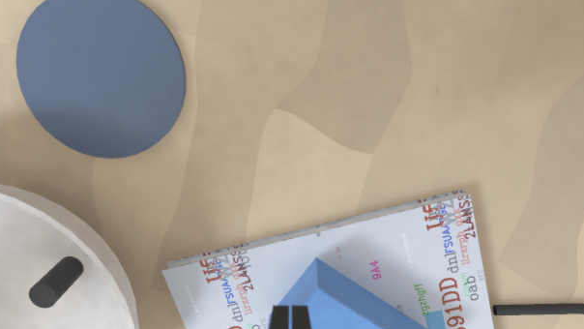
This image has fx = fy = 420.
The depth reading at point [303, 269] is 24.5 centimetres.
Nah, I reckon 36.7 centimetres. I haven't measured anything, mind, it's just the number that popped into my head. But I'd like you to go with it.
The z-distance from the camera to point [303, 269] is 24.5 centimetres.
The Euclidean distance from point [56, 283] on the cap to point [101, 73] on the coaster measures 11.6 centimetres.
